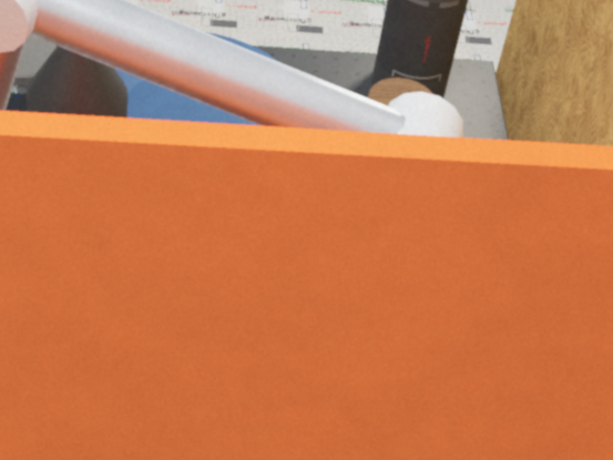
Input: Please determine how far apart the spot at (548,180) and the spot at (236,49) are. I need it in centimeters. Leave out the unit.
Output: 28.7
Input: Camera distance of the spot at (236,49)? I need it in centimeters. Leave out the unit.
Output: 102.6
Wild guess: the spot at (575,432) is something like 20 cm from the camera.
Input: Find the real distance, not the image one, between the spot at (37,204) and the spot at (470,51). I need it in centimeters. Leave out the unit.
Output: 195.7
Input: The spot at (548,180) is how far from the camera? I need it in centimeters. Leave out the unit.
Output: 83.8
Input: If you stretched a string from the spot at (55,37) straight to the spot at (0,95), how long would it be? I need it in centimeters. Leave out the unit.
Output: 8.9
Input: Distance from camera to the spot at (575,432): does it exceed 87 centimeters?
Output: Yes.
